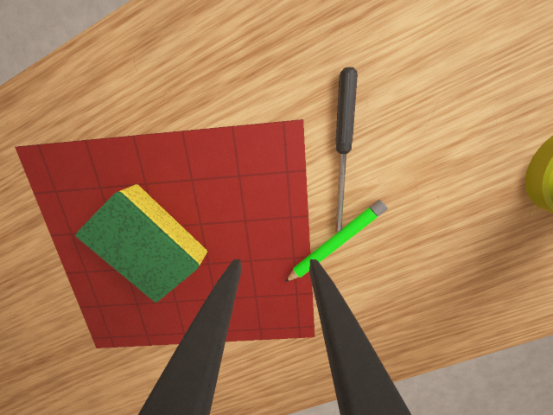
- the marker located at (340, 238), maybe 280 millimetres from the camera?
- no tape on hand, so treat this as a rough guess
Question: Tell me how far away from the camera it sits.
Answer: Around 264 millimetres

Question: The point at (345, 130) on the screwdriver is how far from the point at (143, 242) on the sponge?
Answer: Around 219 millimetres

